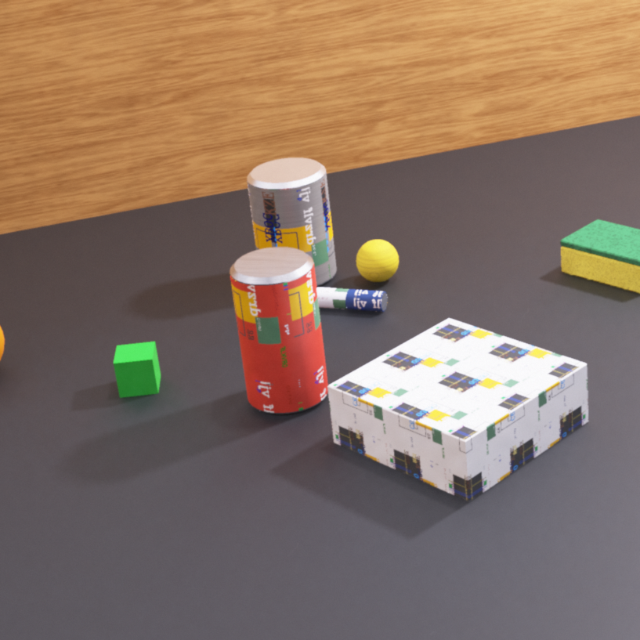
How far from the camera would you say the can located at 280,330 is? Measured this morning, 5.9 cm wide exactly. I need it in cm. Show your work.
Actual size = 5.9 cm (from the question)
Endpoints: (239, 337), (320, 325)
Size in pixels = sqrt((320 - 239)**2 + (337 - 325)**2) = 82 px
Focal length ~ 1470 px
Depth = focal length * actual size / size in pixels = 1470 * 5.9 / 82 = 105.8 cm
